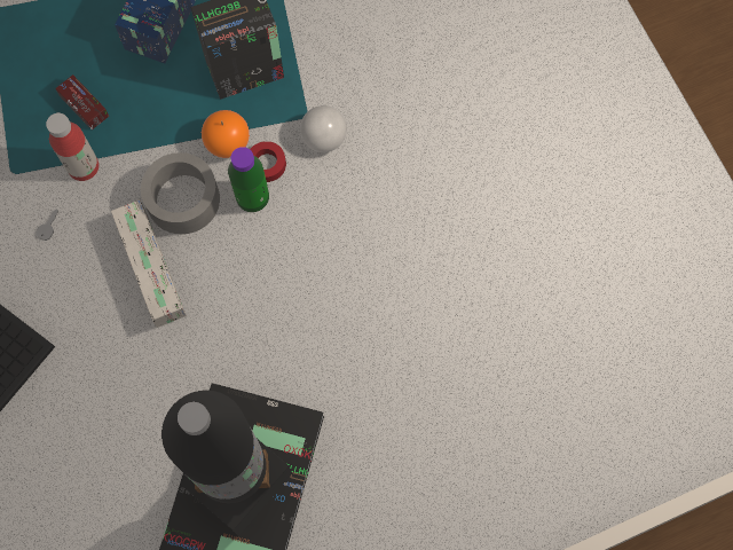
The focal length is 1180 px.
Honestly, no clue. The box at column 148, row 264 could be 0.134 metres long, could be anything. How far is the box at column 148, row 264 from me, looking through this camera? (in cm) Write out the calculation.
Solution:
True span ~ 17.7 cm
Endpoints: (126, 206), (170, 321)
Apparent span = sqrt((170 - 126)**2 + (321 - 206)**2) = 123 px
Depth = focal length * true span / apparent span = 1180 * 17.7 / 123 = 169.8 cm
